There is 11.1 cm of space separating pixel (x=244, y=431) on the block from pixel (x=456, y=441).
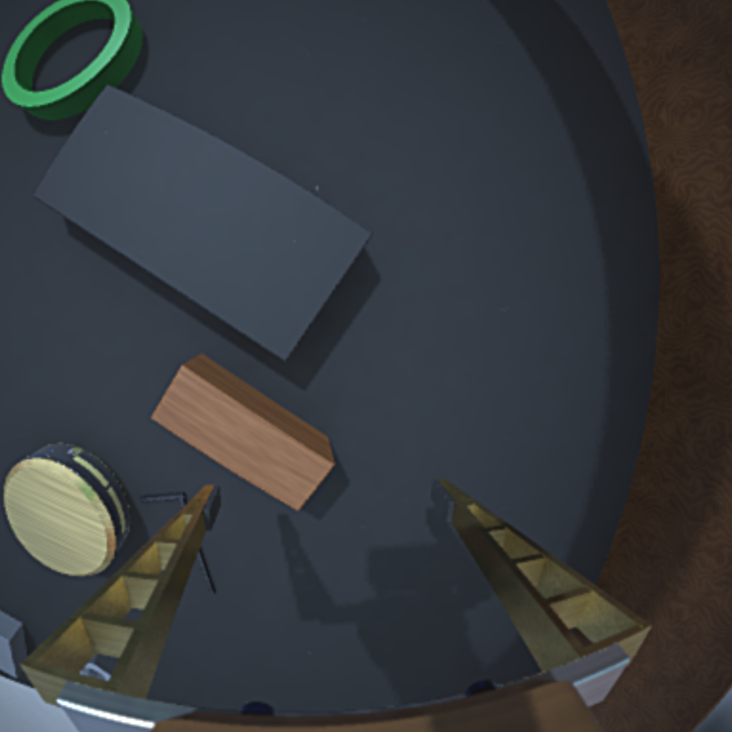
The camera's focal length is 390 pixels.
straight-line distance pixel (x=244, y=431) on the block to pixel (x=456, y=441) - 11.1 cm
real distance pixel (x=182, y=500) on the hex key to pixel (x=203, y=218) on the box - 13.7 cm
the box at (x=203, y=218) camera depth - 13.8 cm
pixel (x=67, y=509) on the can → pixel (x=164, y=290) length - 11.8 cm
